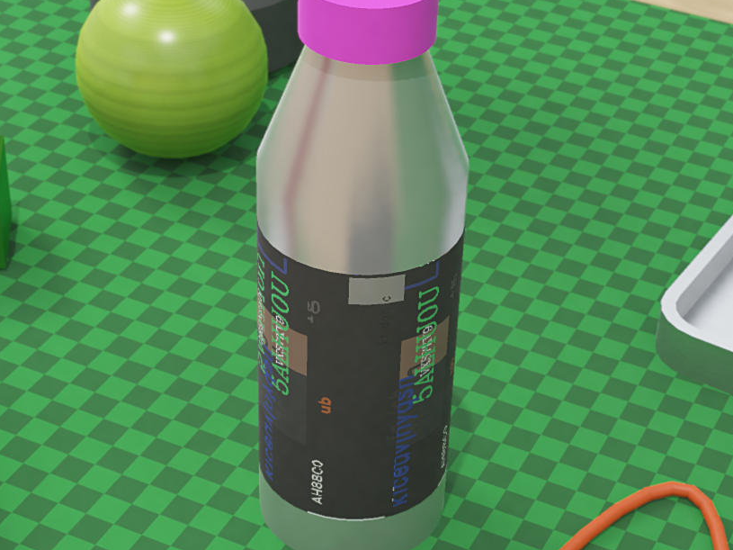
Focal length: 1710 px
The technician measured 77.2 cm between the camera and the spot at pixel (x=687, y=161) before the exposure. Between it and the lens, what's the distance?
Depth: 77.2 cm.
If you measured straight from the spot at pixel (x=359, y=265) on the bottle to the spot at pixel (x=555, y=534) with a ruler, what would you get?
13.9 cm
